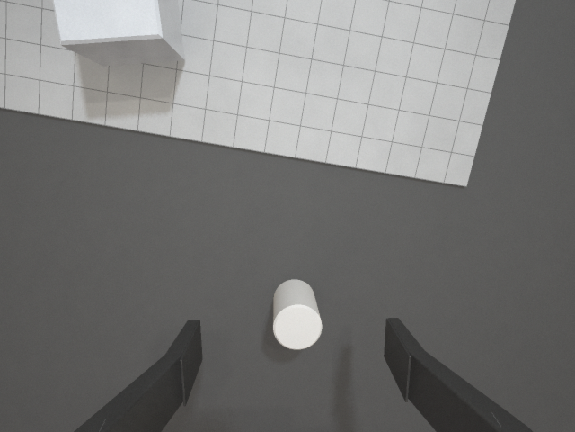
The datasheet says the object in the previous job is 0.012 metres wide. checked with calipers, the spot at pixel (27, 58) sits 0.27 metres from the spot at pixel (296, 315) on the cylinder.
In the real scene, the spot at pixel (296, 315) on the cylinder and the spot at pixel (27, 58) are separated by 0.27 metres, point to point.
